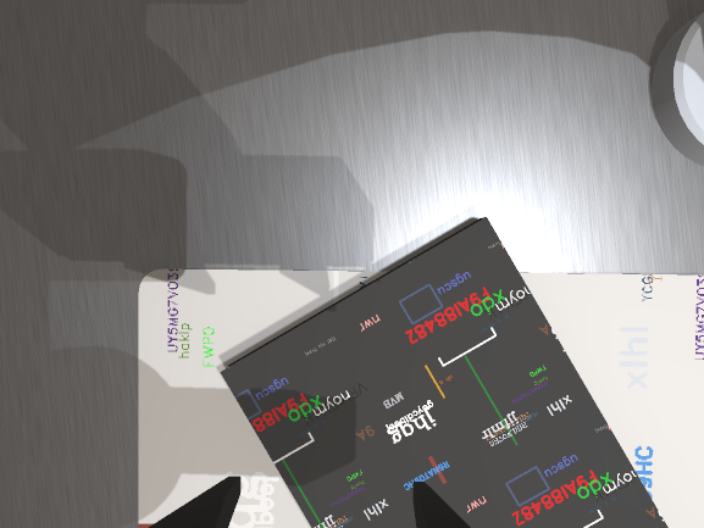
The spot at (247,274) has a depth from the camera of 27.1 cm.
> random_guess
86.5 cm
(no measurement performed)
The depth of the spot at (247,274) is 27.1 cm.
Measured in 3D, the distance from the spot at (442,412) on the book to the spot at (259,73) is 21 cm.
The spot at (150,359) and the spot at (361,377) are 12.1 cm apart.
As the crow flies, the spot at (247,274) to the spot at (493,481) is 17.2 cm.
